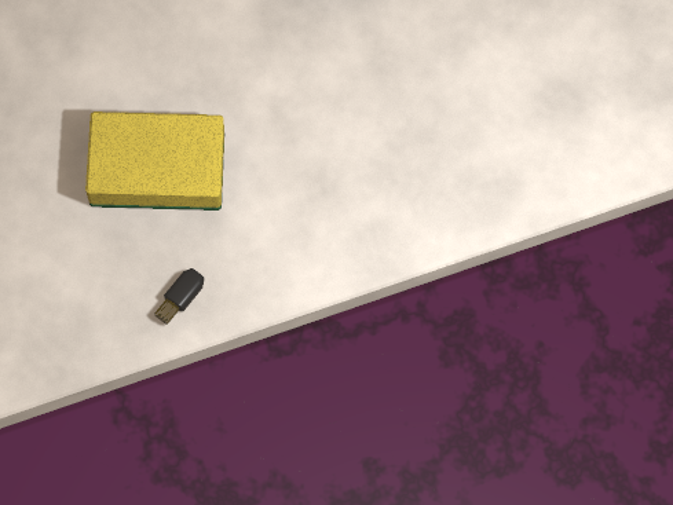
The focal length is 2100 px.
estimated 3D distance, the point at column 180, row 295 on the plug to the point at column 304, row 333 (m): 0.8
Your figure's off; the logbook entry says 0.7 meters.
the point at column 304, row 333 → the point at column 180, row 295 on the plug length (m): 0.7
